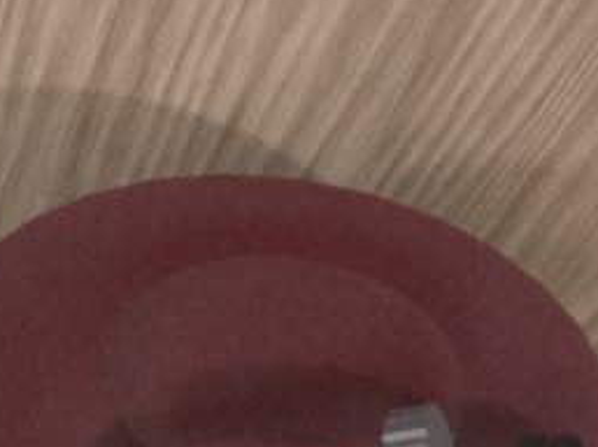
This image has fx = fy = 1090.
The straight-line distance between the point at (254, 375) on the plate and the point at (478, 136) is 8.6 cm.
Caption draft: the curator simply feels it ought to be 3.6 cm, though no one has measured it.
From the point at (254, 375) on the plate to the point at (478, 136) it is 8.6 cm.
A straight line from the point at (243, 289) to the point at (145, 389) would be 4.4 cm long.
